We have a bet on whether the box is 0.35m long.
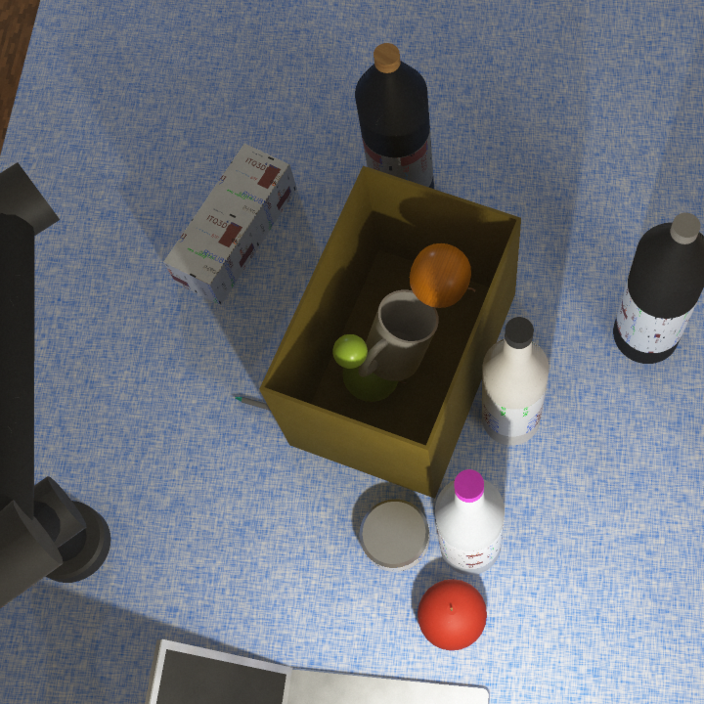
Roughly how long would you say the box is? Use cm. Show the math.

Depth ≈ 152.1 cm
Opposite edges: (188, 288), (274, 157)
Size in pixels = sqrt((274 - 188)^2 + (288 - 157)^2) = 157 px
Focal length ≈ 1140 px
True size = depth * size in pixels / focal length = 152.1 * 157 / 1140 = 20.9 cm
